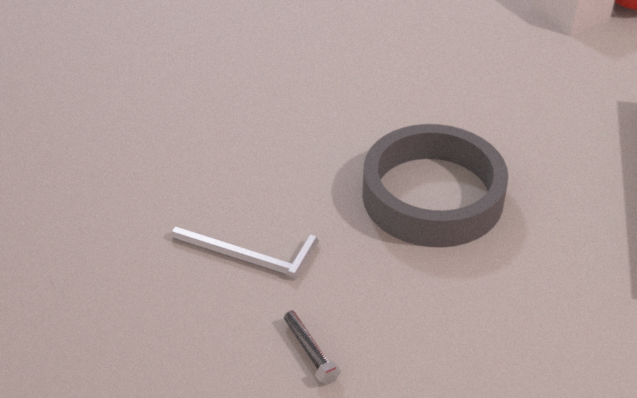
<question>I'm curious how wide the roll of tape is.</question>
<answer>My estimate is 9.2 centimeters.</answer>
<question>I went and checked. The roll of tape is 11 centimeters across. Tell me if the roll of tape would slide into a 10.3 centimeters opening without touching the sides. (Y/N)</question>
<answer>N</answer>
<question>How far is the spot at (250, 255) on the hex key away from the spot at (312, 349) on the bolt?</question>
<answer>Straight line: 10.3 centimeters.</answer>
